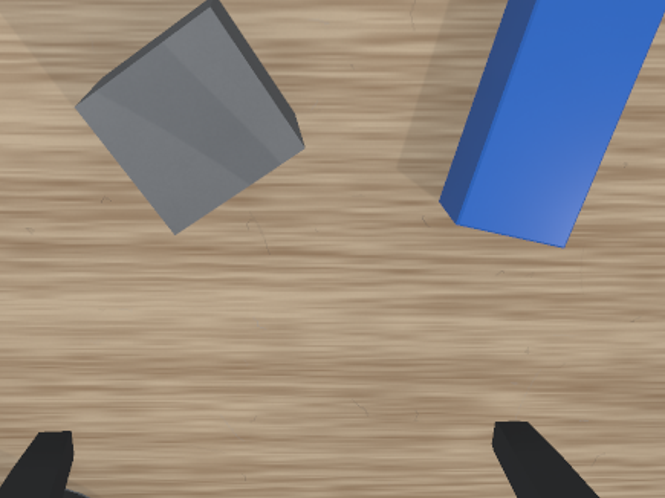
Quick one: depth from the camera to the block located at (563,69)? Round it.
It's roughly 0.22 meters from the lens.
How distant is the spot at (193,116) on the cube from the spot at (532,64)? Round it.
It comes to 0.09 meters.
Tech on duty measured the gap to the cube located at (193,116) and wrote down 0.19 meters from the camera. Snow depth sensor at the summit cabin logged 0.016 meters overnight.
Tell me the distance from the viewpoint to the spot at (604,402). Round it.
The depth is 0.28 meters.
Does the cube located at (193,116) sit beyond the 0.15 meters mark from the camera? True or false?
true
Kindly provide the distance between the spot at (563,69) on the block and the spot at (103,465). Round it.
I get 0.2 meters.
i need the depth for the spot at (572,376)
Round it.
The depth is 0.28 meters.
